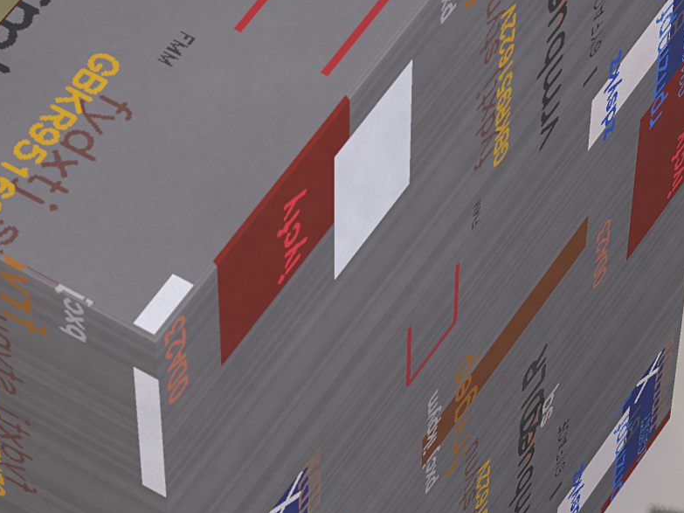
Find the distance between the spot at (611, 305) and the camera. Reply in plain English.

The camera sees the spot at (611, 305) at a depth of 85.1 cm.

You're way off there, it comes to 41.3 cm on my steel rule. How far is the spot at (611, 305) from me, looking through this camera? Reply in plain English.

In camera coordinates, the spot at (611, 305) has a depth of 41.3 cm.

